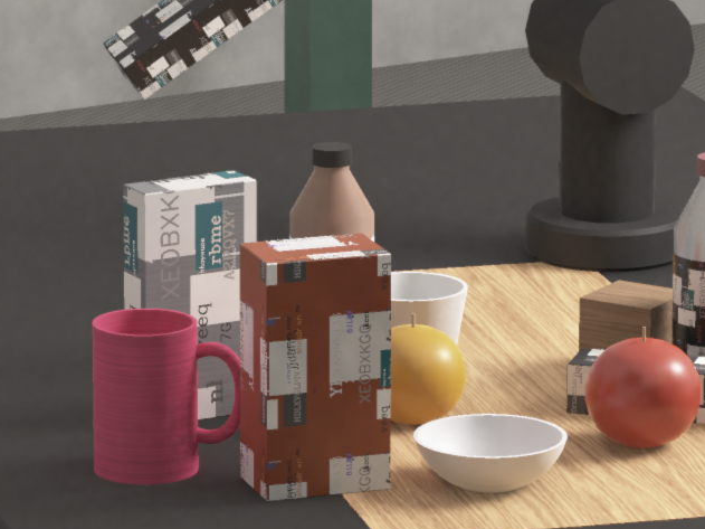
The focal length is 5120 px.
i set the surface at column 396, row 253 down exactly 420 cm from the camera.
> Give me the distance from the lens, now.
420 cm
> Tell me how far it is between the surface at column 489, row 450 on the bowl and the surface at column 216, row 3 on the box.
about 54 cm
